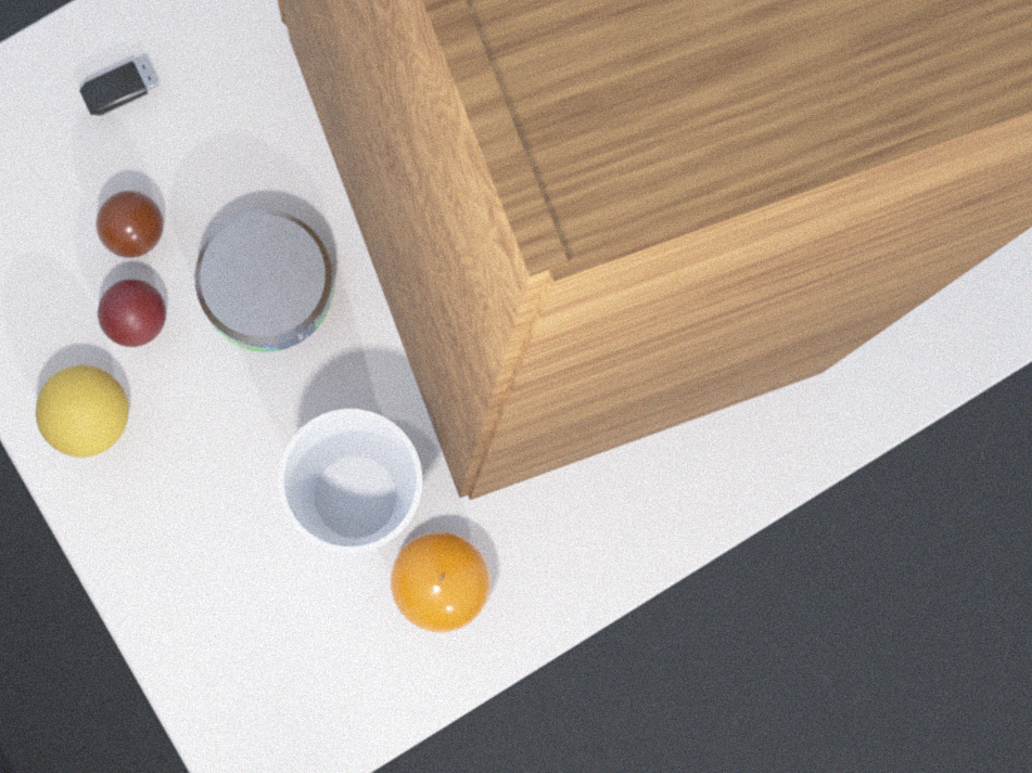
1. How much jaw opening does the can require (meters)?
0.084 m
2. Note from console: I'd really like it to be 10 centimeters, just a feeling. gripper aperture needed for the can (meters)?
0.084 m
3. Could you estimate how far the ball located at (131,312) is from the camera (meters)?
1.04 m
